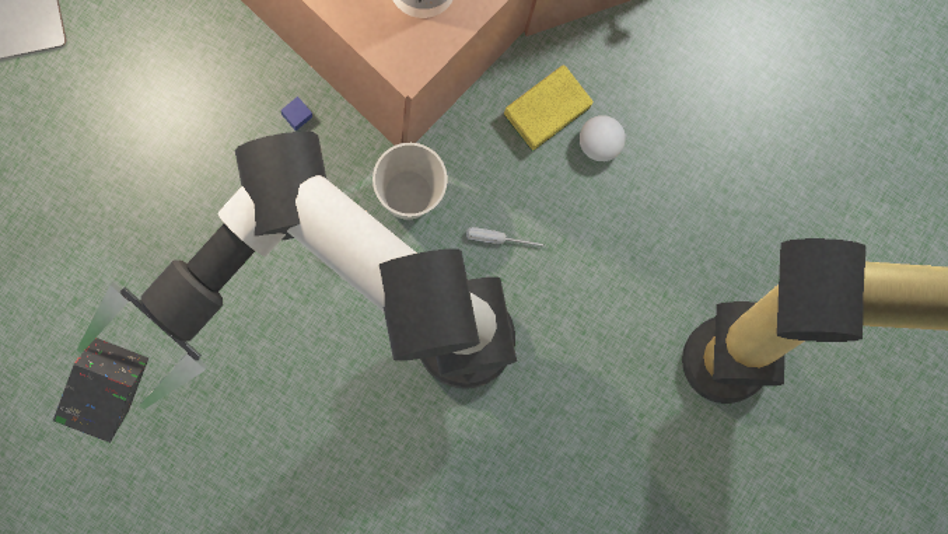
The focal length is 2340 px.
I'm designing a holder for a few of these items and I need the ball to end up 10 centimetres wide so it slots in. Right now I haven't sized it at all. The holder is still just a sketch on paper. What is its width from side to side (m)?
0.05 metres
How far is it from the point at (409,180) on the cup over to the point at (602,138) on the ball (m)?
0.24 metres
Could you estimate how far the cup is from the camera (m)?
2.9 metres
